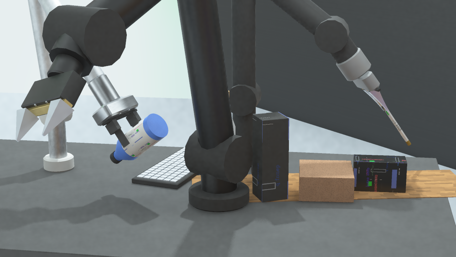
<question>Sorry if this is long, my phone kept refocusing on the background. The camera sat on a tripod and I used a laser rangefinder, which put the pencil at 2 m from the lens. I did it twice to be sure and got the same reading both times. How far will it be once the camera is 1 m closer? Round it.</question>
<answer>That would be 1 m.</answer>
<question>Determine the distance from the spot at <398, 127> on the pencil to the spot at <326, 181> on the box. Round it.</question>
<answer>Straight line: 0.3 m.</answer>
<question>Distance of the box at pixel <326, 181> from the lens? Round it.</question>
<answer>The depth is 1.8 m.</answer>
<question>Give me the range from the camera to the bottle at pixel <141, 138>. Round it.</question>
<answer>Depth: 1.8 m.</answer>
